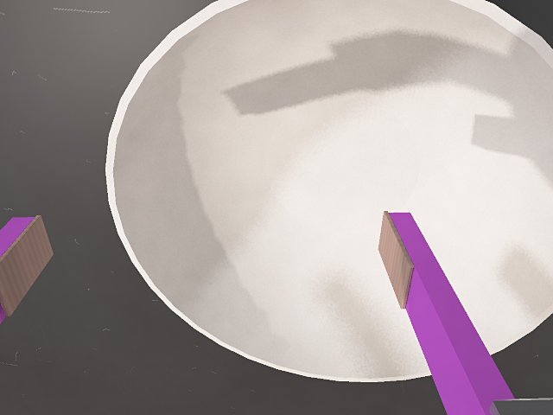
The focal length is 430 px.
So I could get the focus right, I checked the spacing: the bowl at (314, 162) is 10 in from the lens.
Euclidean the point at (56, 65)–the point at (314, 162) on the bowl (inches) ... 6.3
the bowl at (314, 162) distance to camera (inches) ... 10
